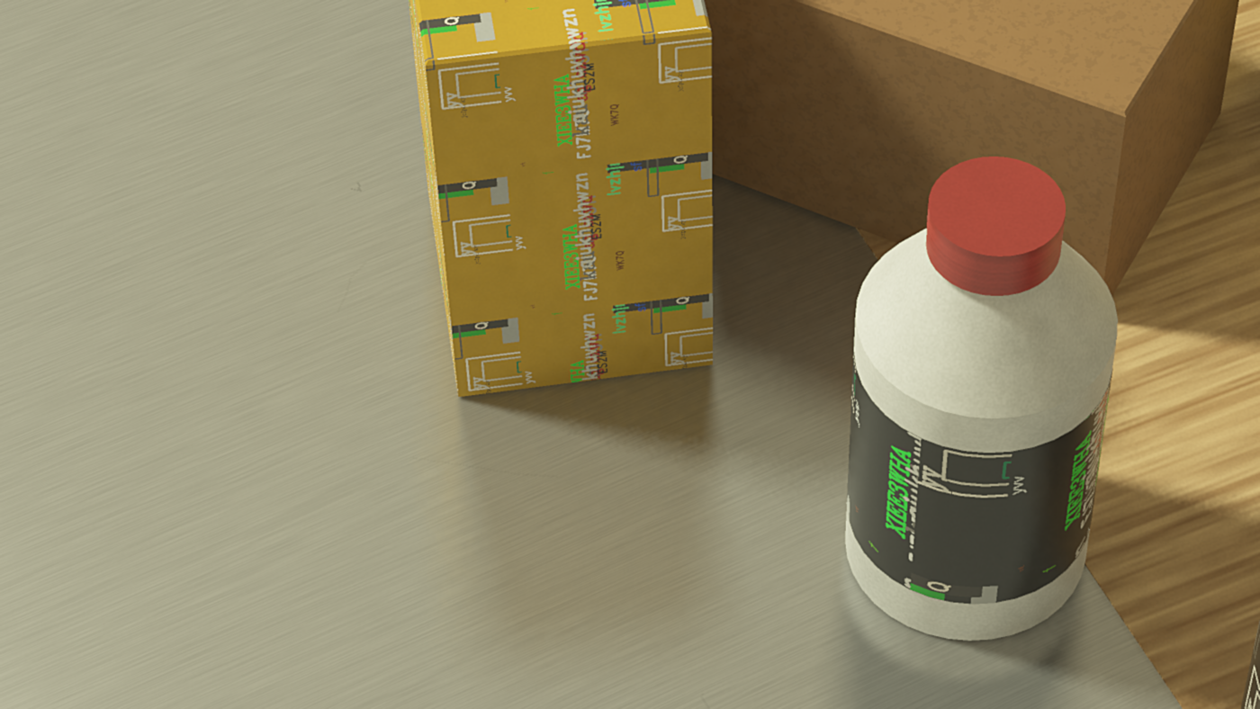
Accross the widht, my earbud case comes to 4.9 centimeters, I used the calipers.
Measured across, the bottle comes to 6 centimeters.
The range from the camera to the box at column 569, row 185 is 78 centimeters.
